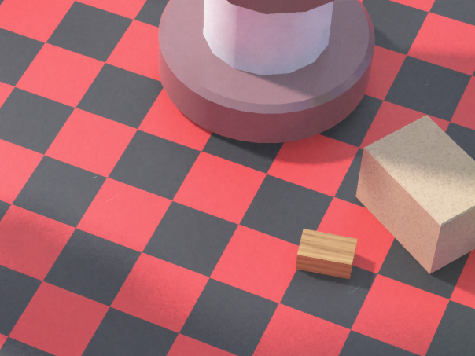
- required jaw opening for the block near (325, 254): 0.031 m
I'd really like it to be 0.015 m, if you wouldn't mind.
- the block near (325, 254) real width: 0.031 m
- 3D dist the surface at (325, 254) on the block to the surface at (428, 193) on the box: 0.068 m
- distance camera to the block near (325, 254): 0.955 m
